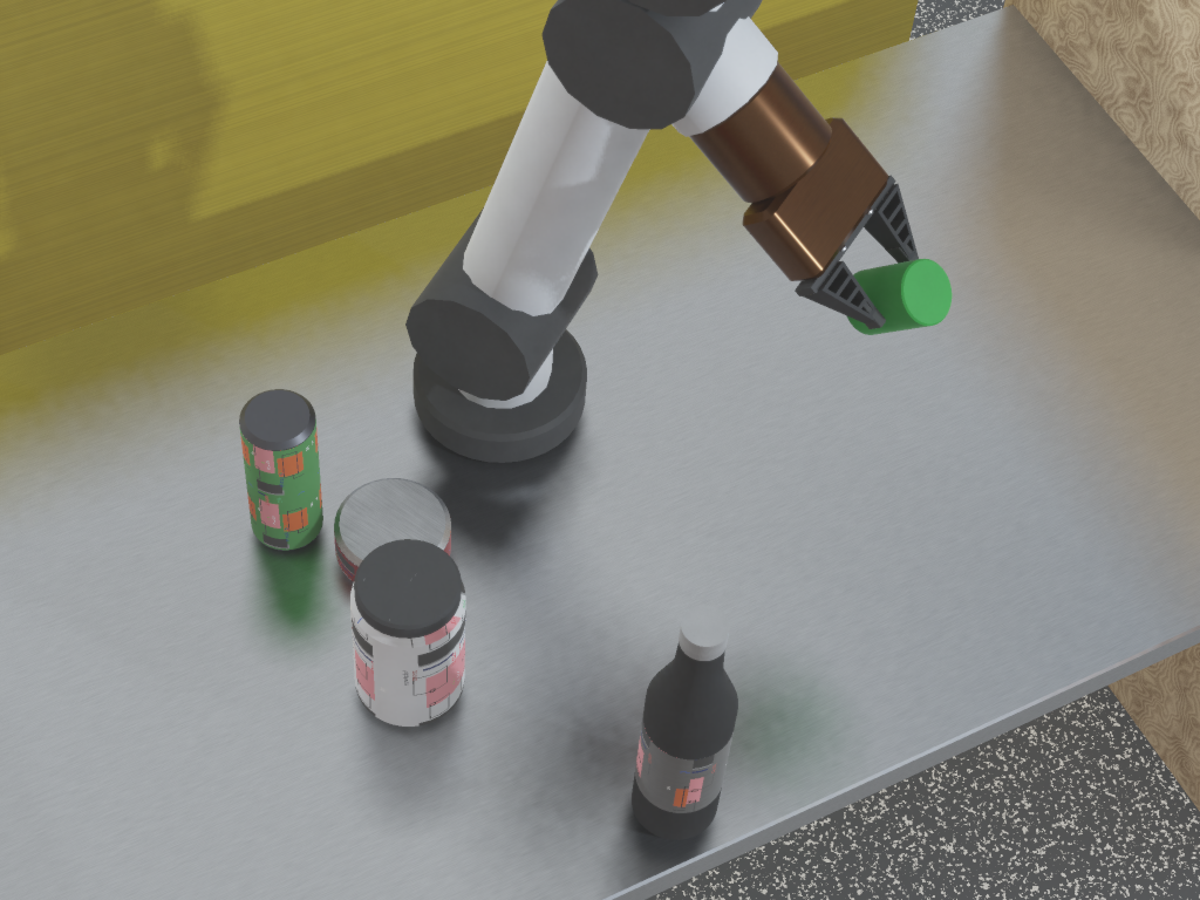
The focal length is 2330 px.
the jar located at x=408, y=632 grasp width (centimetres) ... 7
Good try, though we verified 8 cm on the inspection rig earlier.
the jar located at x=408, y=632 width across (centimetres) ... 8
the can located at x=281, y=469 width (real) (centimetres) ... 5
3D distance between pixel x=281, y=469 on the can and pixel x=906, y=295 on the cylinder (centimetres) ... 49
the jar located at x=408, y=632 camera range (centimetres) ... 163
